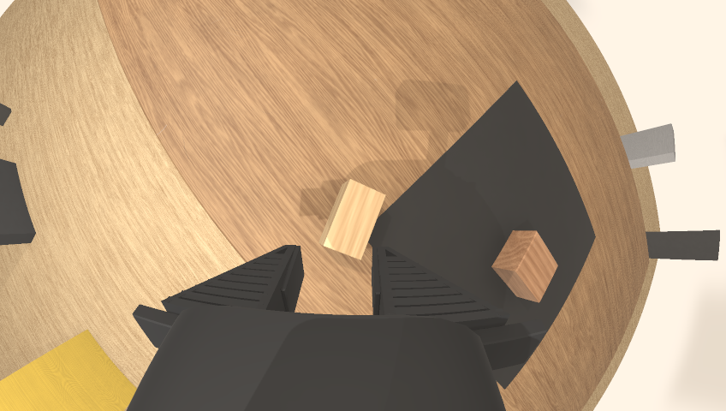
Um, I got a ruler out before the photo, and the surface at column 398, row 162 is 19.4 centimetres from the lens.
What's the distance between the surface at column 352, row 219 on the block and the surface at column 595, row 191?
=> I get 36.5 centimetres.
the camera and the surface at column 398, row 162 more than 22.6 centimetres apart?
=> no
